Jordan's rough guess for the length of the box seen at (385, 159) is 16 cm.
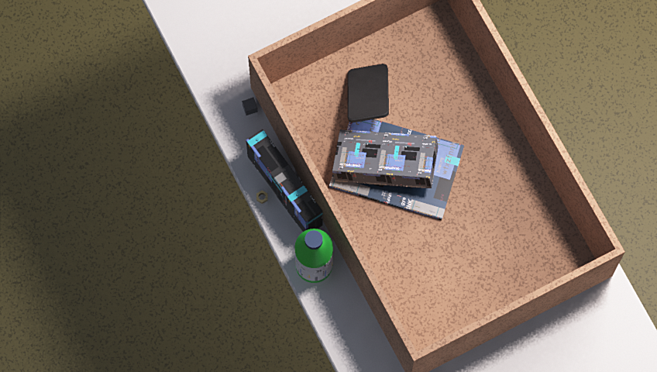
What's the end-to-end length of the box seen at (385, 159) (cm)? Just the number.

18

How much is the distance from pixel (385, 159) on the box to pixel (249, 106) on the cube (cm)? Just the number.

27

